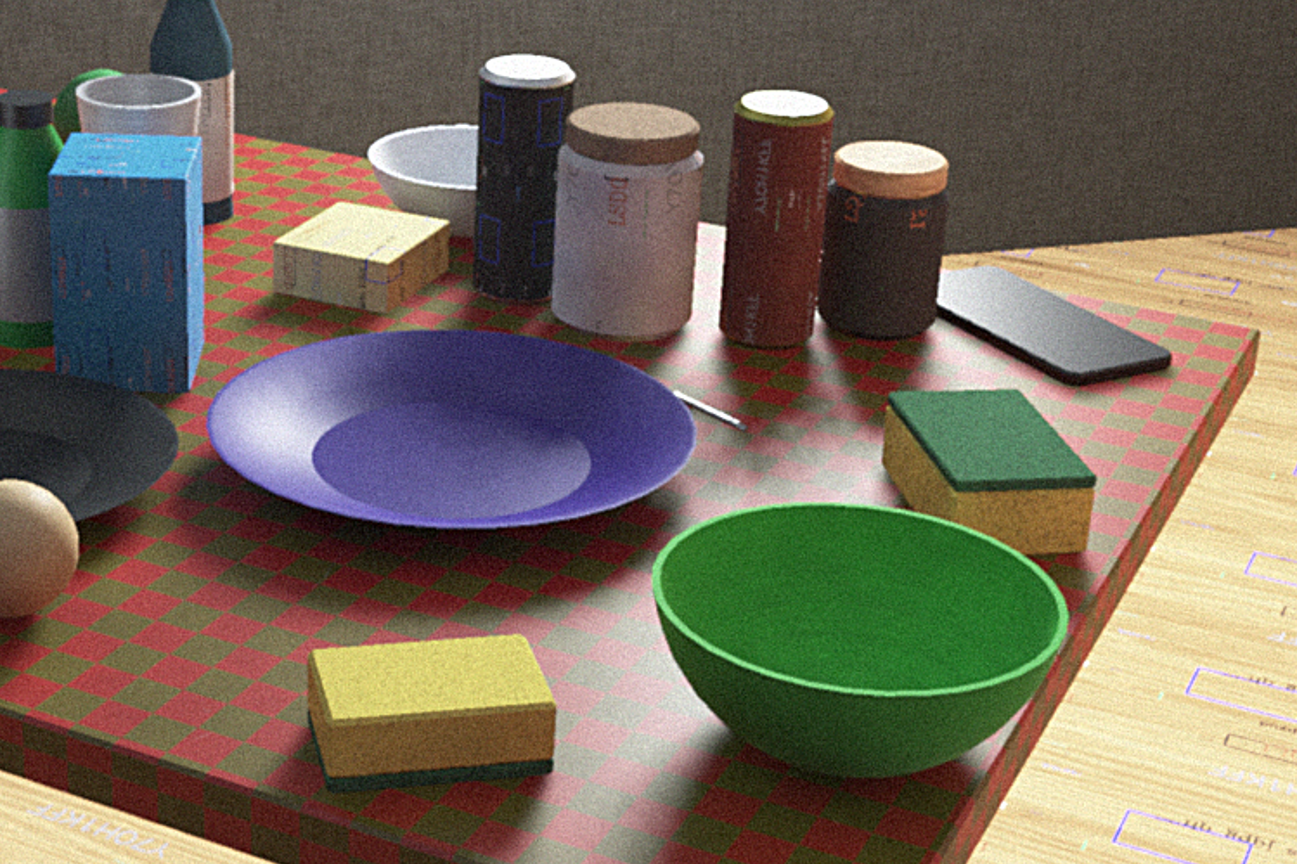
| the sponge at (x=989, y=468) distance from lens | 106.9 centimeters |
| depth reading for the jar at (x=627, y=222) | 127.2 centimeters |
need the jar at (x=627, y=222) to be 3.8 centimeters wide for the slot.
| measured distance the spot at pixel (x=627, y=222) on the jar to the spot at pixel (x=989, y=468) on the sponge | 28.1 centimeters |
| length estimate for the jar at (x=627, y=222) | 13 centimeters |
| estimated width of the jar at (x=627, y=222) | 7.7 centimeters |
